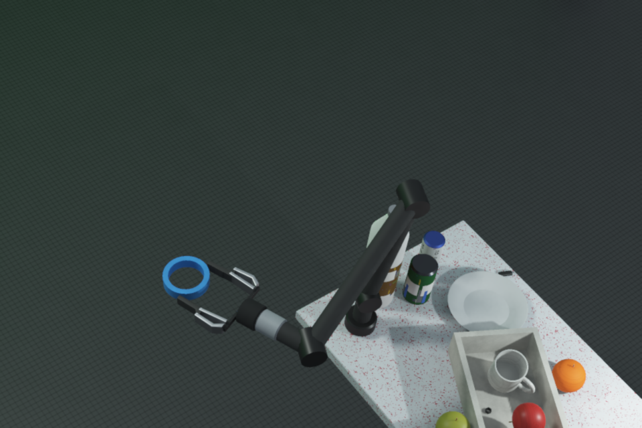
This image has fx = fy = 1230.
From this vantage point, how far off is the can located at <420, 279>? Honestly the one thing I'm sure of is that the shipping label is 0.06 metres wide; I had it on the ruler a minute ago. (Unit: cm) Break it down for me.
Physical span: about 6.4 cm
Opposite edges: (406, 275), (433, 282)
Span in pixels = sqrt((433 - 406)^2 + (282 - 275)^2) = 28 px
Distance = focal length * physical span / span in pixels = 1230 * 6.4 / 28 = 281.1 cm
